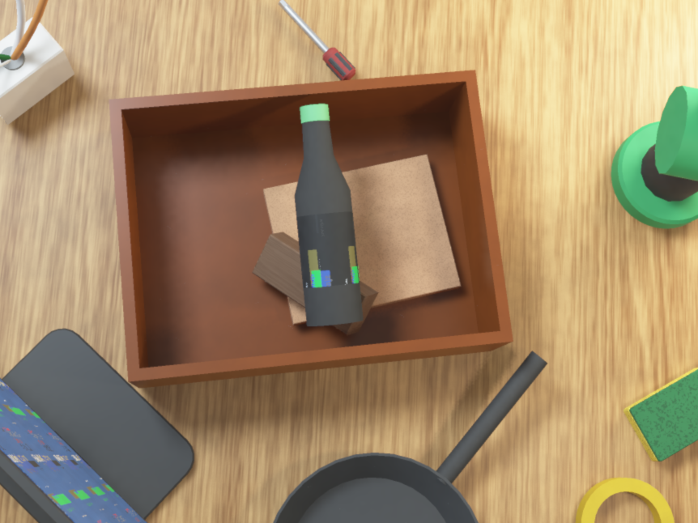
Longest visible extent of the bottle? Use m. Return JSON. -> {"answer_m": 0.23}
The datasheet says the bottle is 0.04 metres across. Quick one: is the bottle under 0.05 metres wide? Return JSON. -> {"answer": true}
